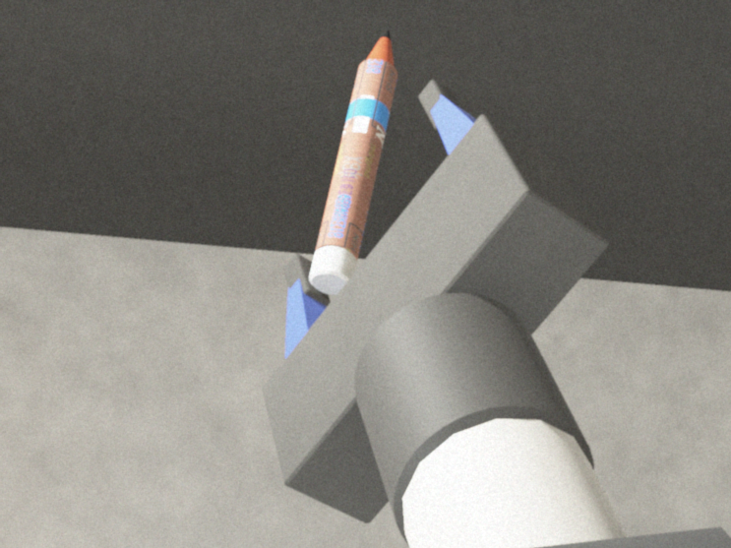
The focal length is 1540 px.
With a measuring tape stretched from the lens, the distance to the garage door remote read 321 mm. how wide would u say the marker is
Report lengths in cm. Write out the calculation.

Depth: about 54.7 cm
Edges: (337, 157), (377, 167)
Size in pixels = sqrt((377 - 337)^2 + (167 - 157)^2) = 41 px
Real size = depth * size in pixels / focal length = 54.7 * 41 / 1540 = 1.5 cm
